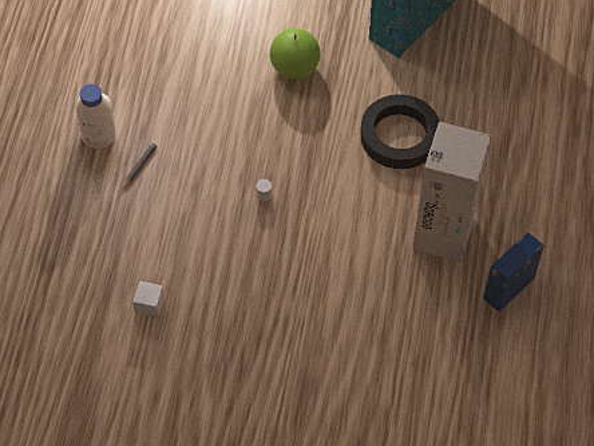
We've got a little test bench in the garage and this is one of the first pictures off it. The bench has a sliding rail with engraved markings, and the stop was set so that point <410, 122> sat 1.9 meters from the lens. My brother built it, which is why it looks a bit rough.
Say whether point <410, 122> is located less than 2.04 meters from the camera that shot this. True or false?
True.
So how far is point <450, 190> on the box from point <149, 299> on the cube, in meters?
0.38
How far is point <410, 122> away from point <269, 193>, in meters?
0.22
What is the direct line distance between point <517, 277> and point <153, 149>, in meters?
0.49
